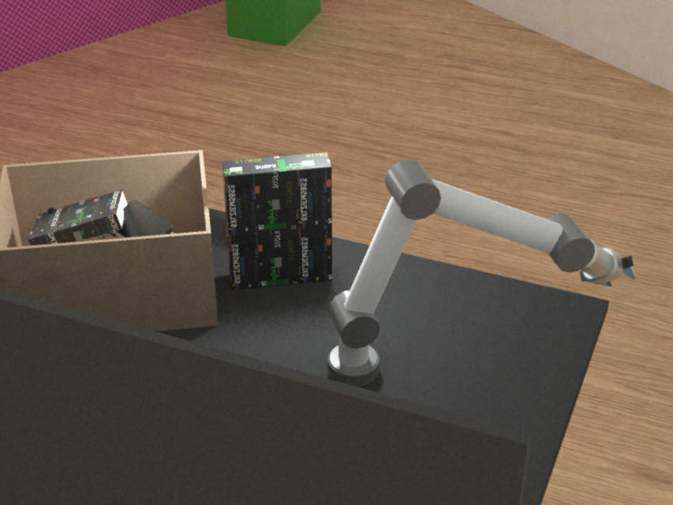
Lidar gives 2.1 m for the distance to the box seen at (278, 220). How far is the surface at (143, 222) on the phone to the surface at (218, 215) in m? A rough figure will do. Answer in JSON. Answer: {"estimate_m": 0.3}
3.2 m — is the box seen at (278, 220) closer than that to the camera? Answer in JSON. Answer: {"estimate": true}
